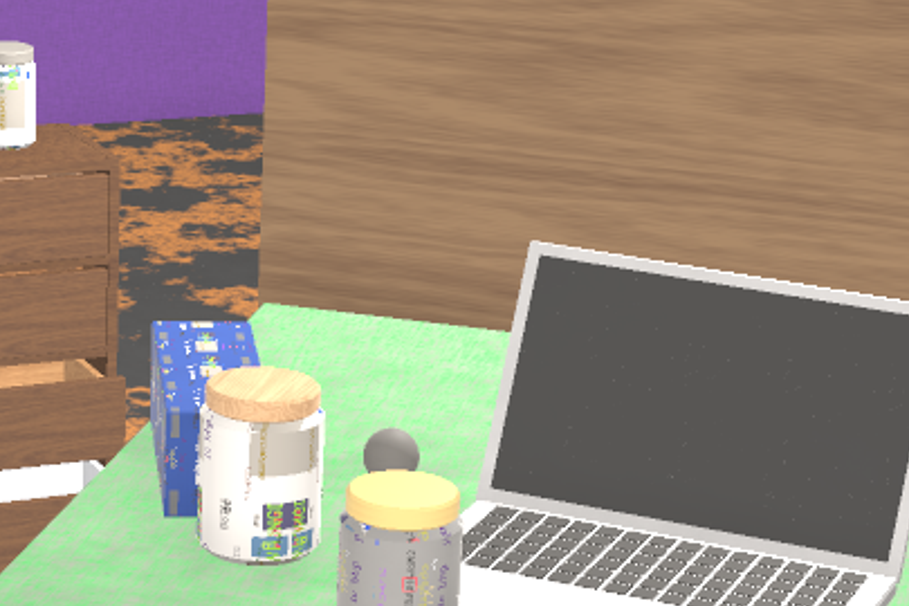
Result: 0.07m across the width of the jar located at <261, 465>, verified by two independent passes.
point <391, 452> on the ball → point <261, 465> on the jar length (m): 0.16
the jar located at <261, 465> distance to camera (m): 1.86
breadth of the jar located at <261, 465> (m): 0.07
